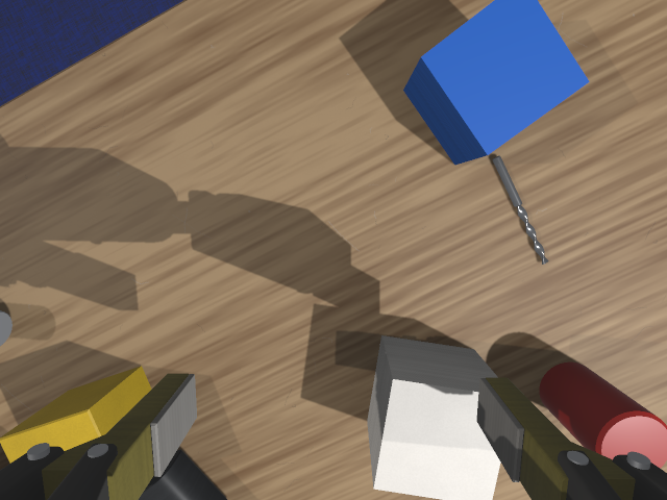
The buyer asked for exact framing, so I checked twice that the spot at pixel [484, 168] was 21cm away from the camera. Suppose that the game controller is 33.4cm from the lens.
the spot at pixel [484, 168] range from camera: 21cm
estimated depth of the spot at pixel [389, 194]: 21.4cm
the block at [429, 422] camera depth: 17.3cm
